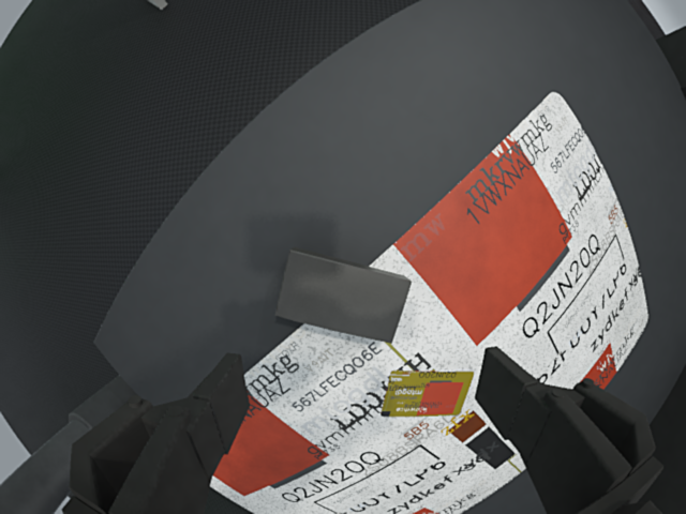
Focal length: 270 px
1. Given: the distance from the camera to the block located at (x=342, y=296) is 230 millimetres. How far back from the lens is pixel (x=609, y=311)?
277 millimetres
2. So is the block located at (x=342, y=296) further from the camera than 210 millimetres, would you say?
yes
